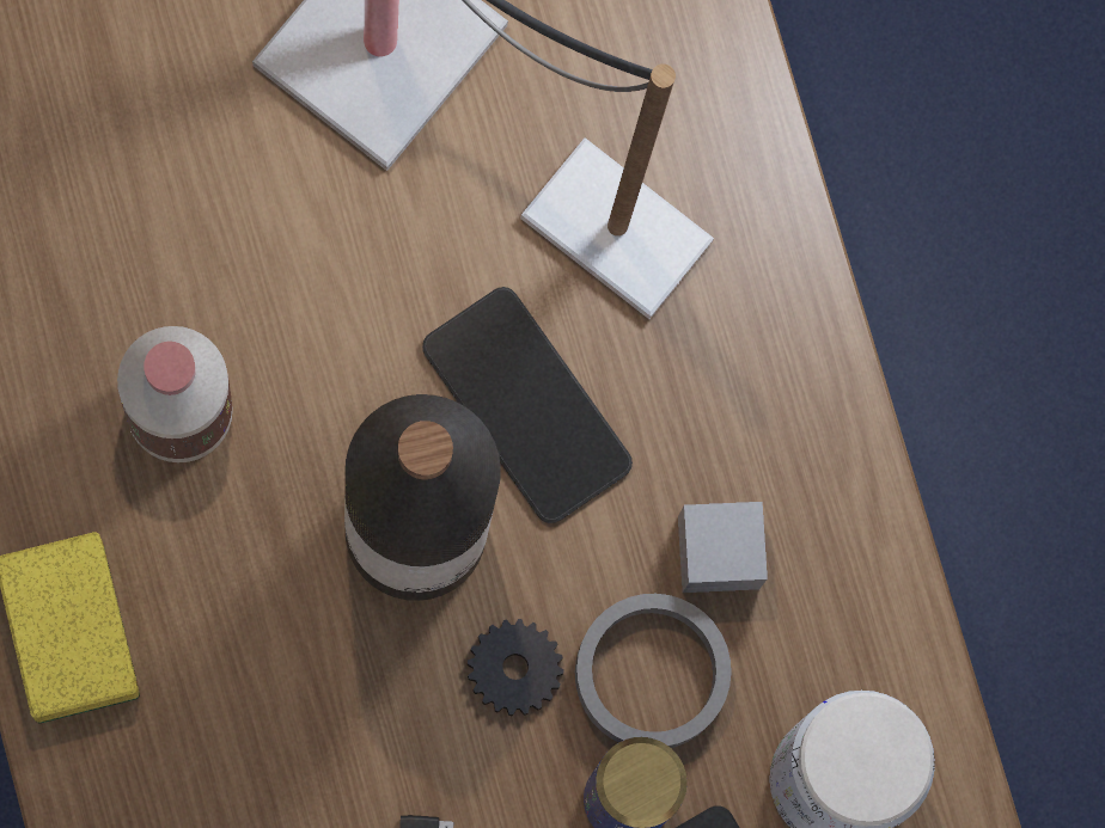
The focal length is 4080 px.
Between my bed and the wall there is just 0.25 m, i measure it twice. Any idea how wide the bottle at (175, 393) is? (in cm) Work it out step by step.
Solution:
Distance from the camera ≈ 243.2 cm
Endpoints: (123, 407), (228, 381)
Span in the image = √((228 − 123)² + (407 − 381)²) = 108 px
Physical span = distance from the camera × span in the image ÷ focal length = 243.2 × 108 ÷ 4080 = 6.4 cm
